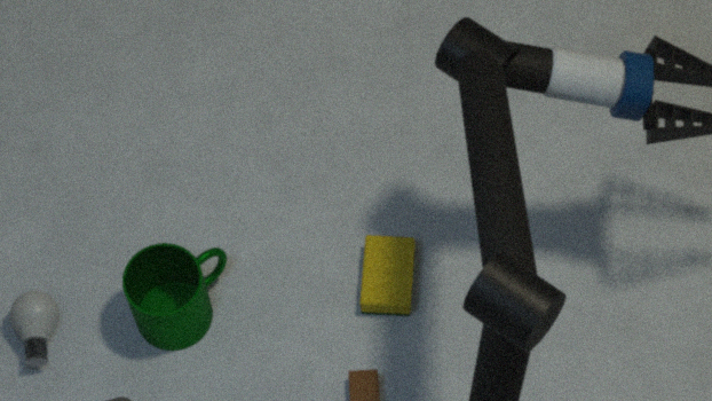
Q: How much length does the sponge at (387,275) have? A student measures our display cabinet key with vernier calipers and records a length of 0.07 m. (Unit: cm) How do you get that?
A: Depth ~ 216.1 cm
Edge pixels: (384, 314), (390, 236)
Size in pixels = sqrt((390 - 384)**2 + (314 - 236)**2) = 78 px
Focal length ~ 1920 px
Actual size = depth * size in pixels / focal length = 216.1 * 78 / 1920 = 8.8 cm
